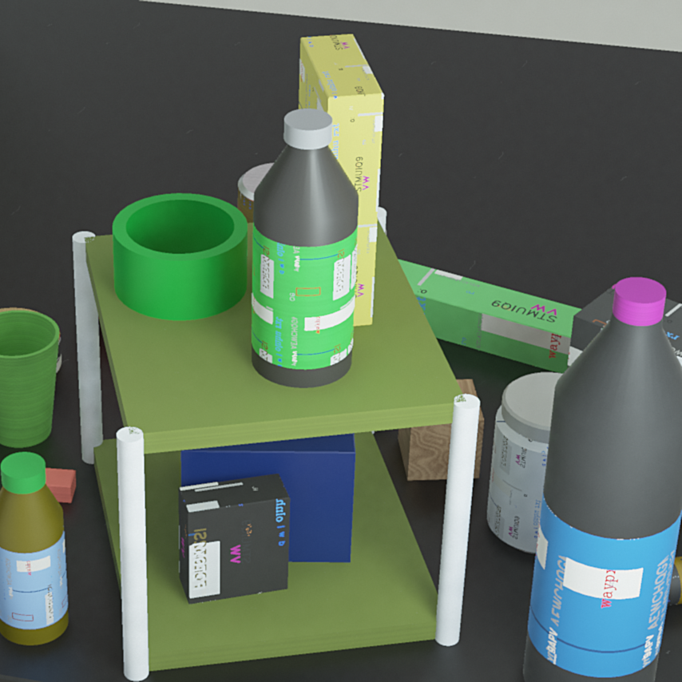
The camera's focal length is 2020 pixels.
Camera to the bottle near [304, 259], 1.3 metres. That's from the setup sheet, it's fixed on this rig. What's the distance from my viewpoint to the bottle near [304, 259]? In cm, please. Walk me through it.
Depth: about 130.0 cm (as stated)
Answer: 130.0 cm
